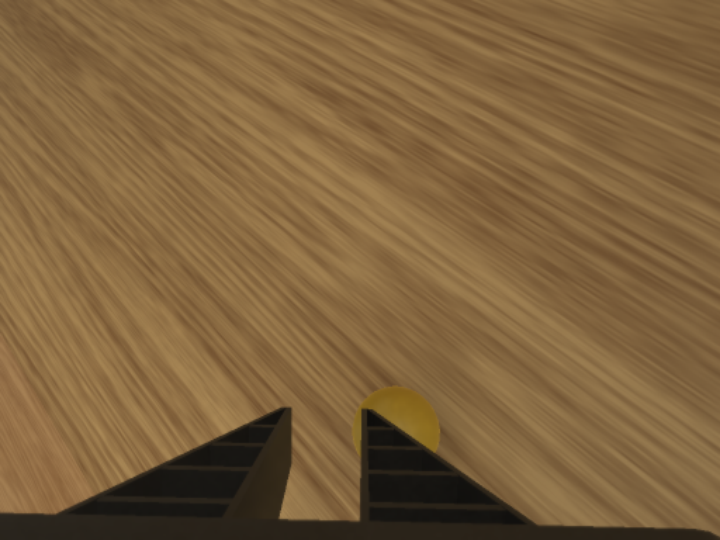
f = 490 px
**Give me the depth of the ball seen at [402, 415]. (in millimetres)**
166 mm

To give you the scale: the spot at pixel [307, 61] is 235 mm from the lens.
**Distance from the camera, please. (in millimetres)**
235 mm

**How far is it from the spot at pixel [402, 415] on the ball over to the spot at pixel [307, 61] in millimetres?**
169 mm

